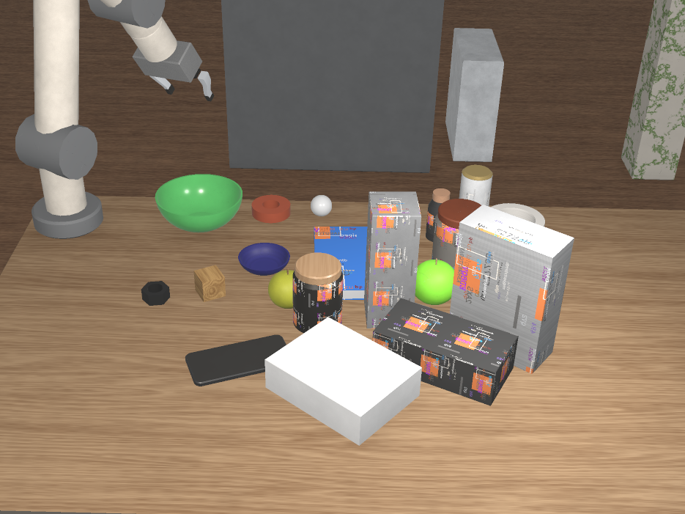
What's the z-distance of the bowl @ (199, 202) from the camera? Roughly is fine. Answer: I'd say 1.7 meters.
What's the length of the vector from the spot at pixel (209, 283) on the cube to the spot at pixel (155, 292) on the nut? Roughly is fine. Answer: About 0.1 meters apart.
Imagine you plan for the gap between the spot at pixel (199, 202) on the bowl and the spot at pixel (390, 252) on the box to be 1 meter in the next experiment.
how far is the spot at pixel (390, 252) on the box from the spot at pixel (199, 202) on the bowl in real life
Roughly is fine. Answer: Looks like 0.5 meters.
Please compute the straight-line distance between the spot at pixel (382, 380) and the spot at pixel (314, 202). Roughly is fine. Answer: approx 0.5 meters
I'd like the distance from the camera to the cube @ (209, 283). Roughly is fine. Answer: Approximately 1.5 meters.
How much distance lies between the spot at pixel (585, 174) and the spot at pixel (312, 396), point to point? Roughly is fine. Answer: 2.7 meters
